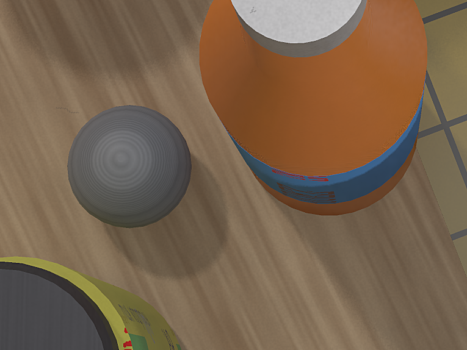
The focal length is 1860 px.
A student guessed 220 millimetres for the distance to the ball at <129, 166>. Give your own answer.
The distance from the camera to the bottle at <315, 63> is 420 millimetres.
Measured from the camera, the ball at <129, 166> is 582 millimetres away.
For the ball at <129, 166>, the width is 39 millimetres.
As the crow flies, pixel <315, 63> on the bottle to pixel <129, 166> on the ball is 177 millimetres.
